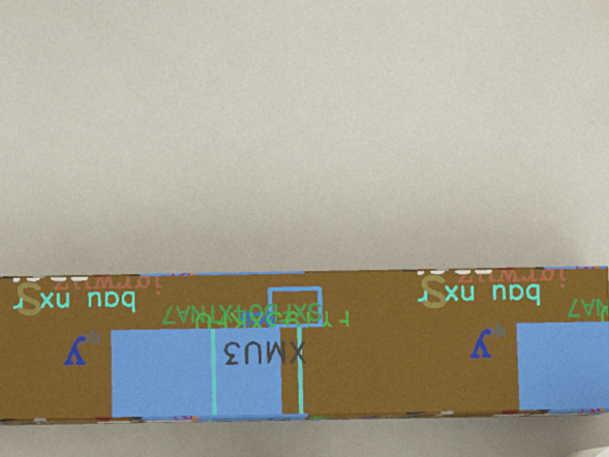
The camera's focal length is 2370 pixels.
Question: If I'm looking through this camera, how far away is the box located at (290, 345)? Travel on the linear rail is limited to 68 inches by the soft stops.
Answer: Close to 29.6 inches.

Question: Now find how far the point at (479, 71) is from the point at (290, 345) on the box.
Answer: Looks like 4.8 inches.

